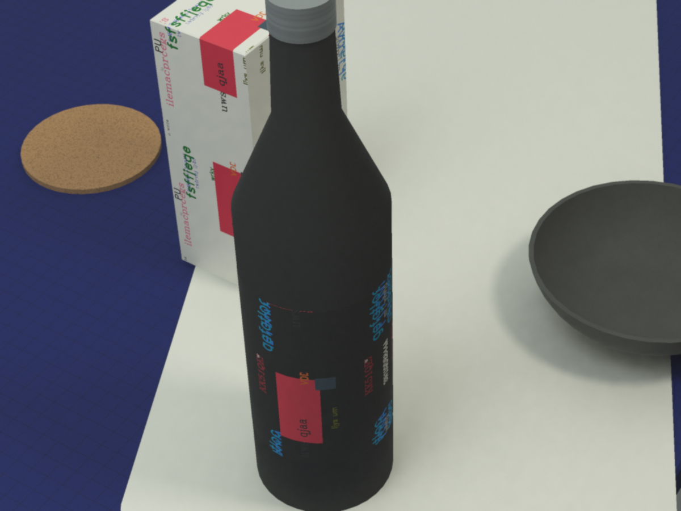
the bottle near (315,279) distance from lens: 67.6 cm
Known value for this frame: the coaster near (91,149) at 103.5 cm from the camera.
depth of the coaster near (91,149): 103.5 cm
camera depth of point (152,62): 112.1 cm
